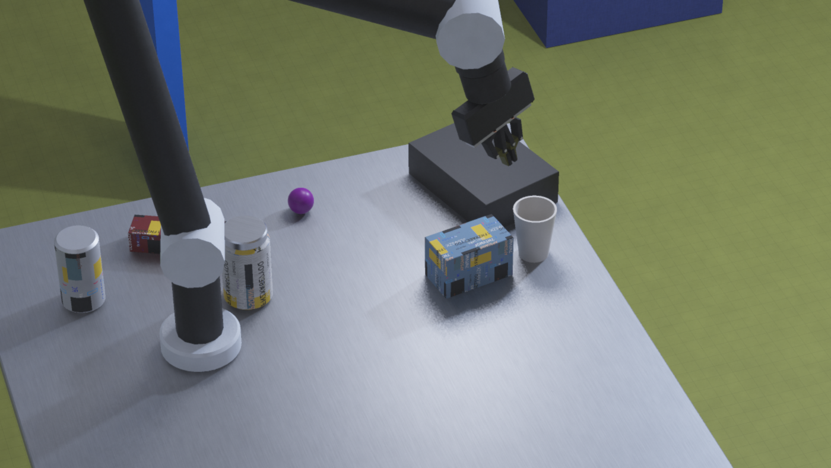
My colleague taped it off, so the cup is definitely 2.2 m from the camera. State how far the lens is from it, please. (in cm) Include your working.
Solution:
Distance ~ 220.0 cm (as stated)
No estimate is needed, so the answer is 220.0 cm.
